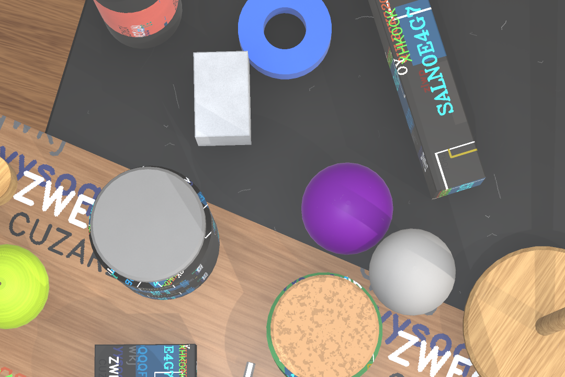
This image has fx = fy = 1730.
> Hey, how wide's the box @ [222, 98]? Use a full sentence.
The width of the box @ [222, 98] is 0.04 metres.
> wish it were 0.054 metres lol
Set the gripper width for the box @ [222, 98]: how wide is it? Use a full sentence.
The span of the box @ [222, 98] from edge to edge is 0.04 metres.
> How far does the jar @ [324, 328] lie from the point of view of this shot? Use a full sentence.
The camera is separated from the jar @ [324, 328] by 1.153 metres.
